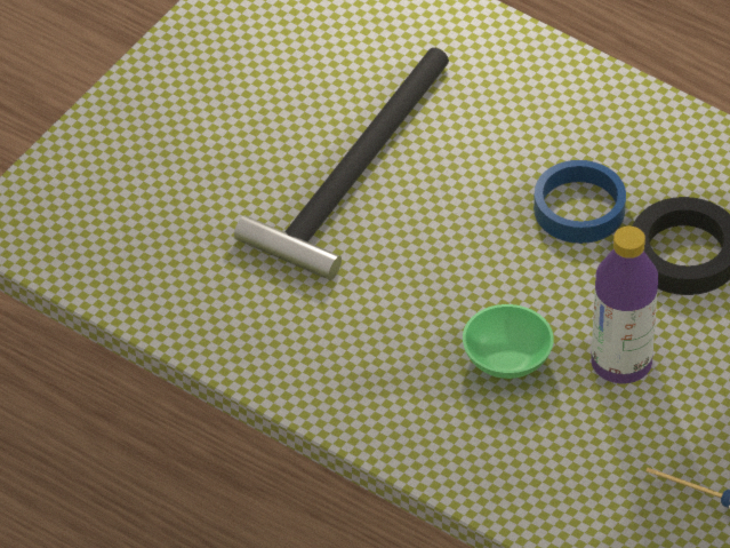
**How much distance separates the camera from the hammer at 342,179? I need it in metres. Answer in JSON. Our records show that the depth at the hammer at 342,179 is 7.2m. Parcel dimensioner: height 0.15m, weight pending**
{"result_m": 7.2}

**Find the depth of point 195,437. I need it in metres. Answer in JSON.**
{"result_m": 8.04}

